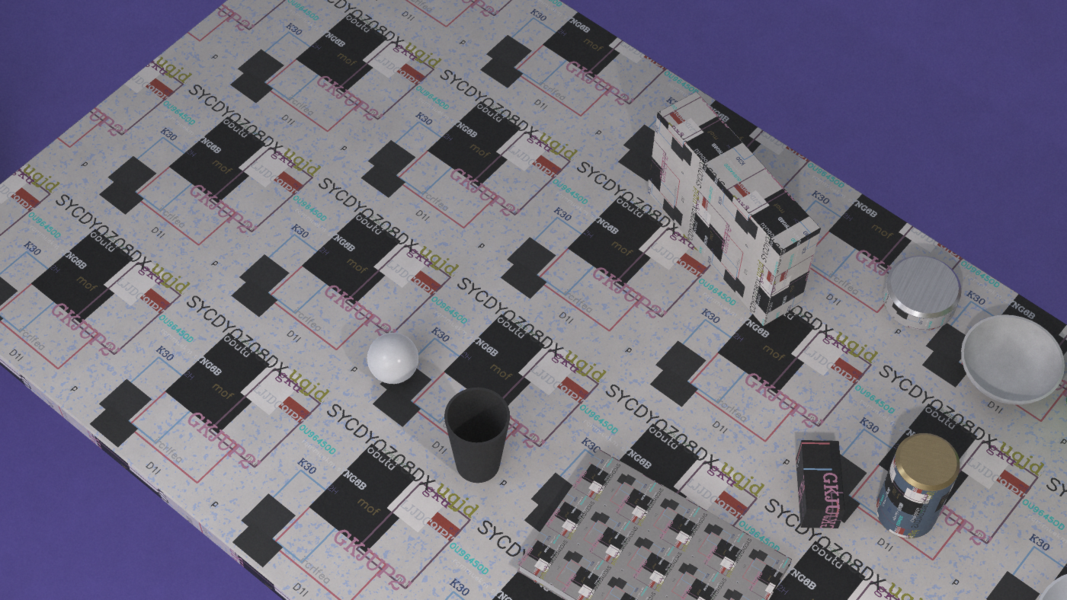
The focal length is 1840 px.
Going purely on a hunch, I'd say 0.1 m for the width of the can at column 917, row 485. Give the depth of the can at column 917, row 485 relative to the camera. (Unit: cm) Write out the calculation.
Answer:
Physical span ≈ 6.4 cm
Edge pixels: (888, 472), (945, 499)
Span in pixels = √((945 - 888)² + (499 - 472)²) = 63 px
Depth = focal length · physical span / span in pixels = 1840 · 6.4 / 63 = 186.9 cm
